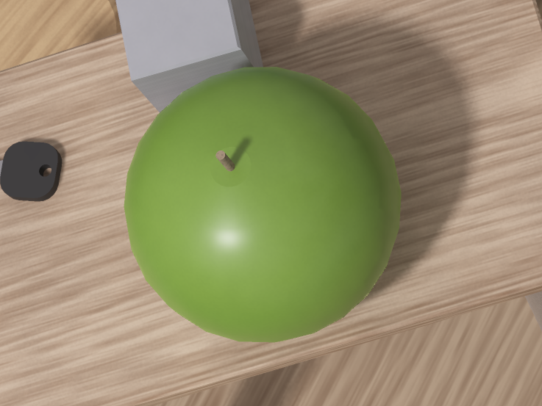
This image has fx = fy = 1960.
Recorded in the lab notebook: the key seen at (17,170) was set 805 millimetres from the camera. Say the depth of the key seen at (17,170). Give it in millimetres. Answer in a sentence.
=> The camera is 805 millimetres from the key seen at (17,170).
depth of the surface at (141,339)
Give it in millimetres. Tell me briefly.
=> Depth: 777 millimetres.
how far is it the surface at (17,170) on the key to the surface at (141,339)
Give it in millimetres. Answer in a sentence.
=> It comes to 90 millimetres.
